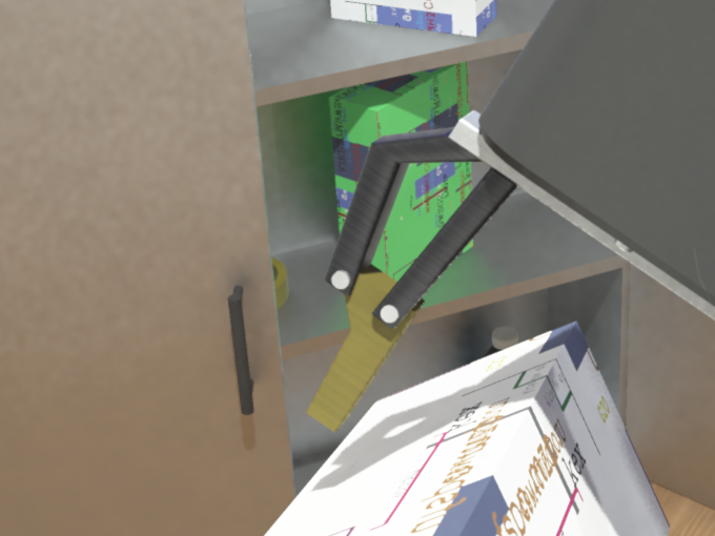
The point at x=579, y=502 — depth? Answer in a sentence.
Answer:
The distance between the lens and the point at x=579, y=502 is 45.1 cm.
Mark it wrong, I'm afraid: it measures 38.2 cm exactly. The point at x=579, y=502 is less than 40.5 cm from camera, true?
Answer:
yep
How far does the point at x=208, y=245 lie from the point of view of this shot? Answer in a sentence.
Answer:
The distance from the camera to the point at x=208, y=245 is 119.5 cm.
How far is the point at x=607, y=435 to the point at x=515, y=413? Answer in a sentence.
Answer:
The point at x=607, y=435 and the point at x=515, y=413 are 6 cm apart.
